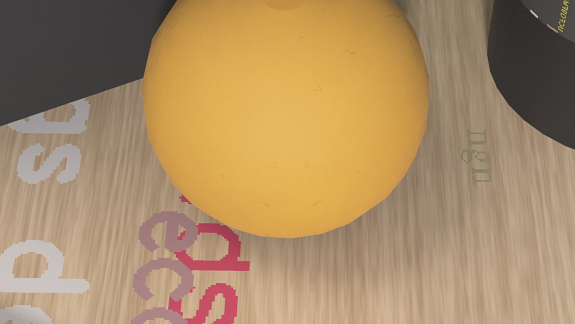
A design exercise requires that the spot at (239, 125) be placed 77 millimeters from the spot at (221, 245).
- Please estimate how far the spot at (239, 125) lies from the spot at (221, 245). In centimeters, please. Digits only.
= 5.8
